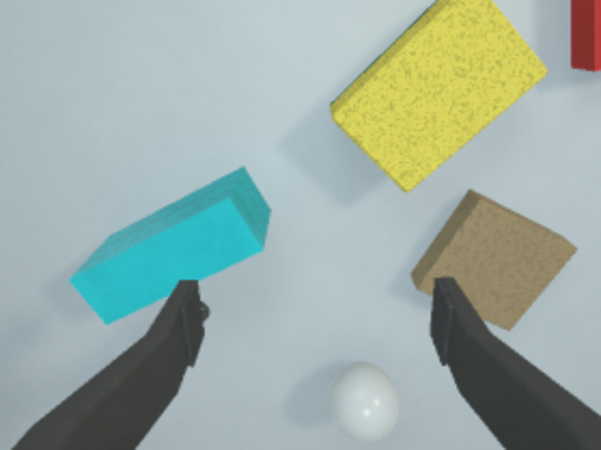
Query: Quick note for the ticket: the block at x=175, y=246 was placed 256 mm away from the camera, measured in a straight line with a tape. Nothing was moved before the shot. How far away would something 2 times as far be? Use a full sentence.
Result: It works out to 512 mm.
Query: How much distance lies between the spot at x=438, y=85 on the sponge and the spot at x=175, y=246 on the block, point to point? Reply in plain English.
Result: Straight-line distance, the spot at x=438, y=85 on the sponge to the spot at x=175, y=246 on the block: 187 mm.
